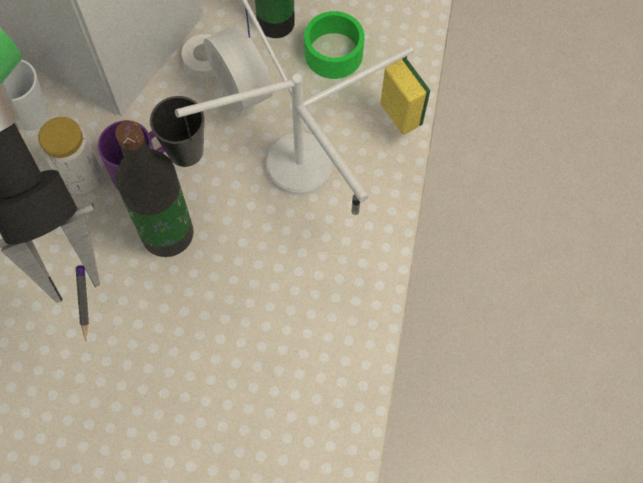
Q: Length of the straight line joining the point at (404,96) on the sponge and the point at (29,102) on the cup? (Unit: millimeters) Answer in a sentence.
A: I'd say 532 millimeters.
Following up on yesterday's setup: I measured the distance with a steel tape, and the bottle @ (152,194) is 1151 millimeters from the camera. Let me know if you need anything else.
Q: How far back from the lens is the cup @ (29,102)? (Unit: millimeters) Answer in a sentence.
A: The camera is 1328 millimeters from the cup @ (29,102).
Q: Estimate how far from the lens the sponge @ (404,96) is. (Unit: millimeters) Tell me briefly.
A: Depth: 1257 millimeters.
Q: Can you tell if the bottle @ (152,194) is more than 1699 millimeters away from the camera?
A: Nope
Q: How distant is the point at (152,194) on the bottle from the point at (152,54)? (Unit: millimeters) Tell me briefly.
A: Straight line: 336 millimeters.
